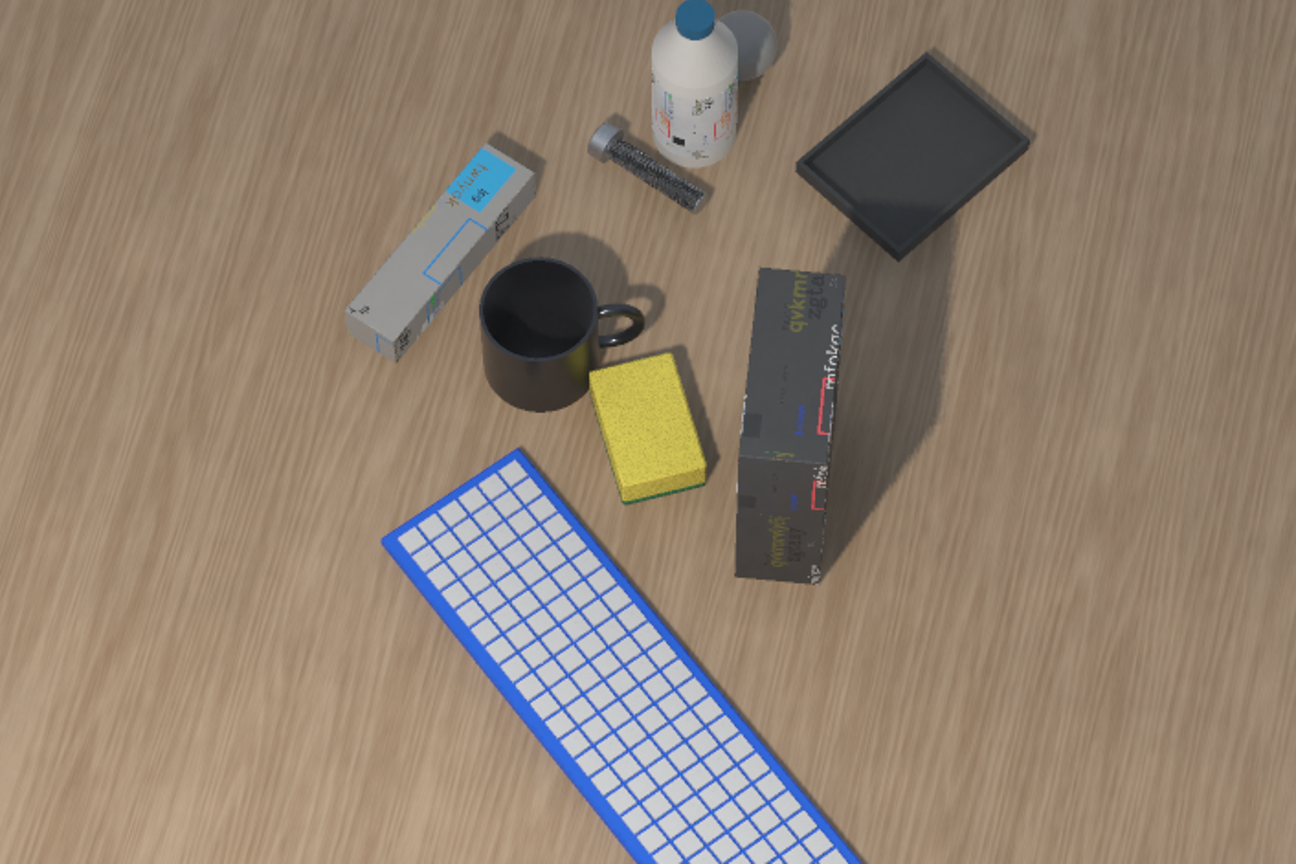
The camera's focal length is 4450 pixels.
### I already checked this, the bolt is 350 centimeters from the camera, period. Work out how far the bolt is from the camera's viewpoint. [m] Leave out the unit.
3.5

